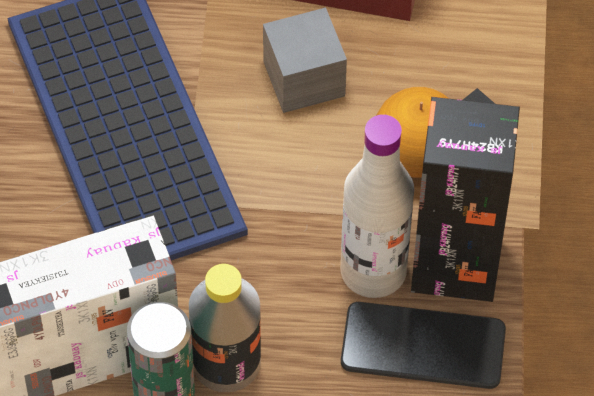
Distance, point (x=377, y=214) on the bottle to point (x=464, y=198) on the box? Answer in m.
0.08m or so.
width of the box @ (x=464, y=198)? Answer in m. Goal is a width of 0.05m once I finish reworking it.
0.07m
